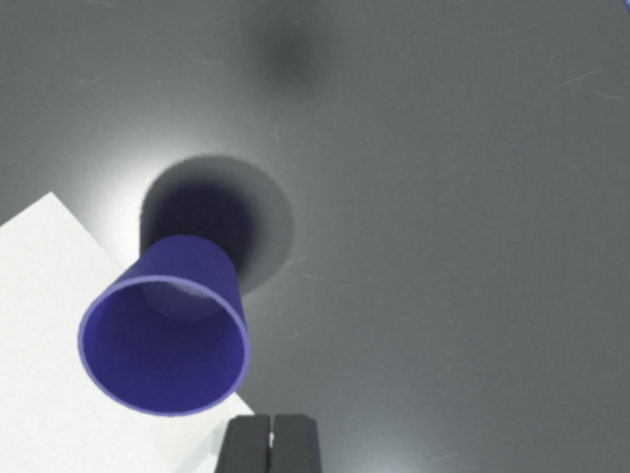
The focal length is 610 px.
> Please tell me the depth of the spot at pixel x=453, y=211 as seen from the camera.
0.376m
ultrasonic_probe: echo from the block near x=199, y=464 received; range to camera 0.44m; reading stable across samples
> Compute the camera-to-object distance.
0.44m
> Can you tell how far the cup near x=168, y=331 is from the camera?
0.399m
